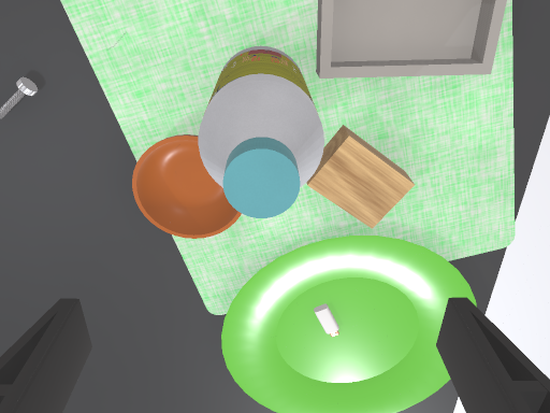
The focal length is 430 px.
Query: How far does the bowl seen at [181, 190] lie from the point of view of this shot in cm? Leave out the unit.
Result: 32.4
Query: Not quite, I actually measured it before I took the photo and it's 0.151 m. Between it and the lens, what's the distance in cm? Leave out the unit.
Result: 15.1
